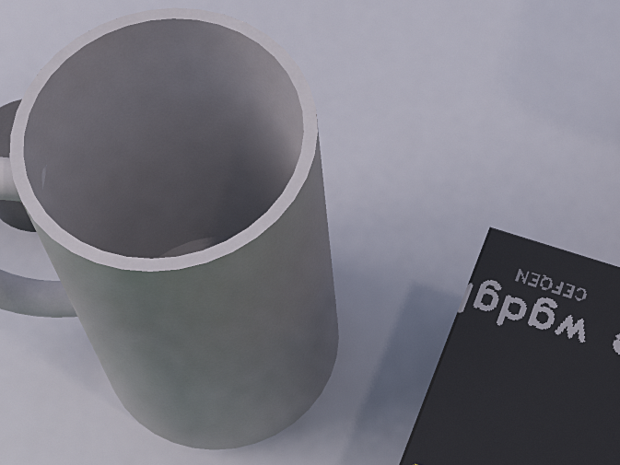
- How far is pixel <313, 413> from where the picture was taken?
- About 39 centimetres.
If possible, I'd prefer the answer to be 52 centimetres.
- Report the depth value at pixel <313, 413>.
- About 39 centimetres.
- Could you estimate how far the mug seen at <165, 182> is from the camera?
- About 38 centimetres.
